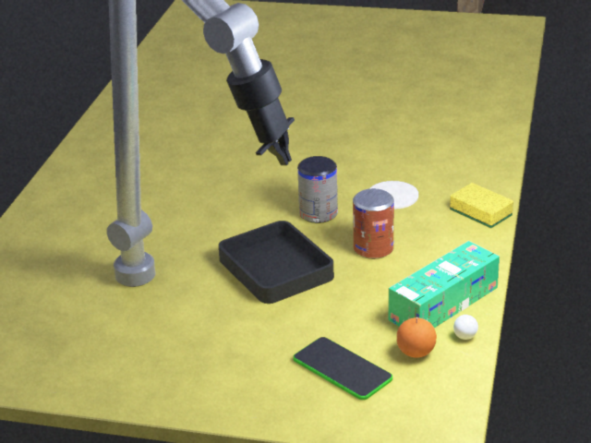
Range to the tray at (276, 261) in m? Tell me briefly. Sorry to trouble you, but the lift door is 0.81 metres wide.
The distance from the camera to the tray at (276, 261) is 2.25 metres.
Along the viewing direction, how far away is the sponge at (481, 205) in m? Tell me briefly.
Along the camera's viewing axis, the sponge at (481, 205) is 2.33 metres out.
